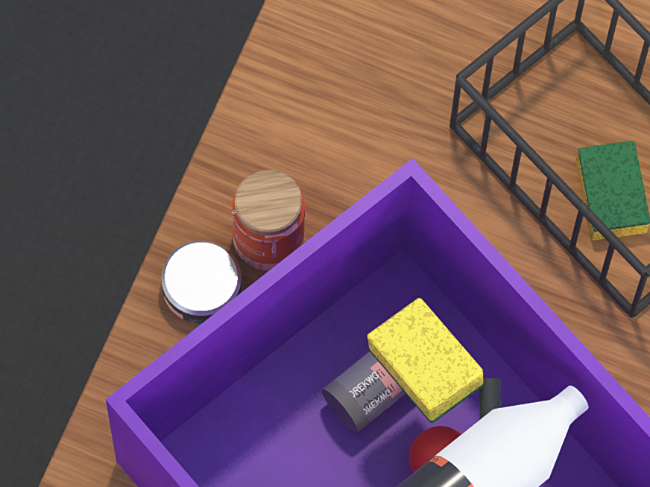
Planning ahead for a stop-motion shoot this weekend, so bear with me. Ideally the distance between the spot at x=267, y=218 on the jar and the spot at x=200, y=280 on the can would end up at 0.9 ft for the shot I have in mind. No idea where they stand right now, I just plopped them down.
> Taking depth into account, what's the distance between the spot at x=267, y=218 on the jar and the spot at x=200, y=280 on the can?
Roughly 0.4 ft
